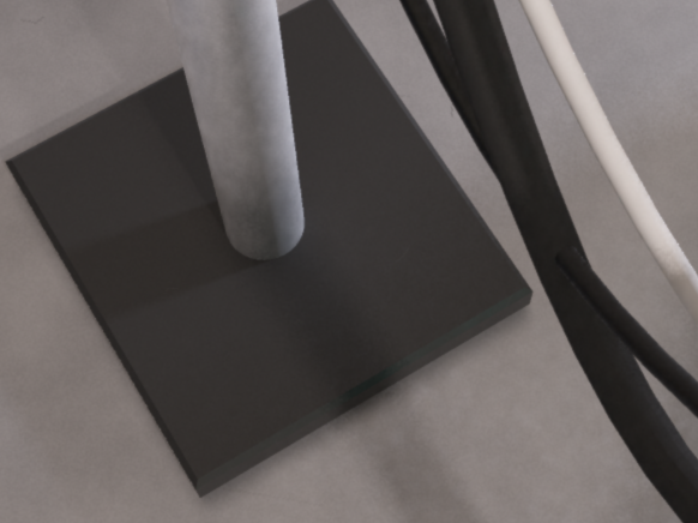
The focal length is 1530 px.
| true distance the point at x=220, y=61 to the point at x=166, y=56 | 0.162 meters. |
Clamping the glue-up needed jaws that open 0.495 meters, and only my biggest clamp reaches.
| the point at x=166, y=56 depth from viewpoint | 0.506 meters. |
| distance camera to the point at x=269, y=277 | 0.462 meters. |
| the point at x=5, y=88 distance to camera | 0.504 meters. |
